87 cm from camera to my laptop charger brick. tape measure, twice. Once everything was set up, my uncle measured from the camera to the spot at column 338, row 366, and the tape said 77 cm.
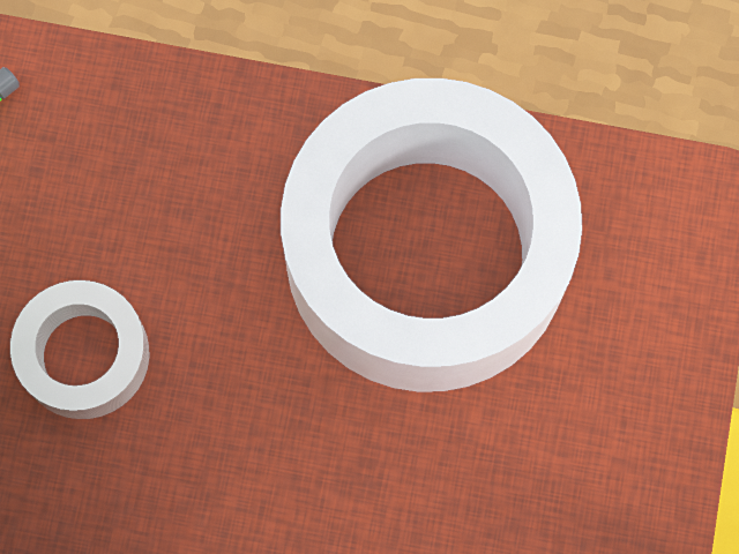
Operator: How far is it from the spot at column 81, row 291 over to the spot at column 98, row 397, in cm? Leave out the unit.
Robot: 5
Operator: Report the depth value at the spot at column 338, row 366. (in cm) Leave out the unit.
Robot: 77
